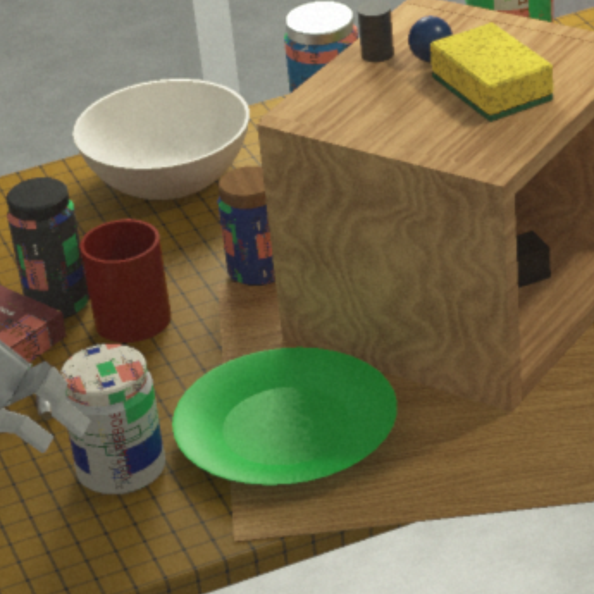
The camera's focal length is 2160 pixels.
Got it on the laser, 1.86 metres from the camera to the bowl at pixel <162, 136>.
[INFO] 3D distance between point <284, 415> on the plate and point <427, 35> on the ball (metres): 0.29
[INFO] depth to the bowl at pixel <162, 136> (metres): 1.86
